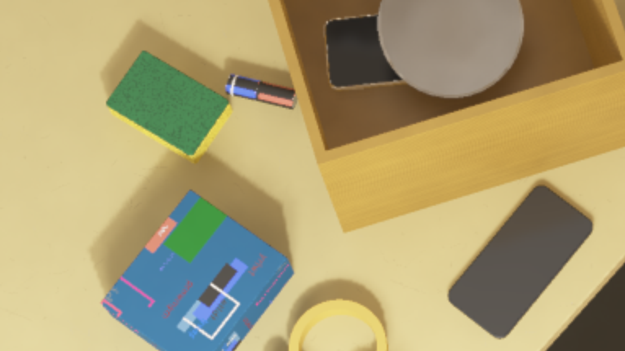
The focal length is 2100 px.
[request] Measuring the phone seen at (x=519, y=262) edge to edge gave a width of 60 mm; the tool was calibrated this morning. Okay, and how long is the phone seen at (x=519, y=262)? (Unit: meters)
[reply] 0.13 m.
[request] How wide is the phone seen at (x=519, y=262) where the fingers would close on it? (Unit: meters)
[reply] You said it's 0.06 m.
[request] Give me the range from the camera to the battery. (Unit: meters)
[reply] 1.77 m from the camera.
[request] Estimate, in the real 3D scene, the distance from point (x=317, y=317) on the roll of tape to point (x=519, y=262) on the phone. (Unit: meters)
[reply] 0.17 m
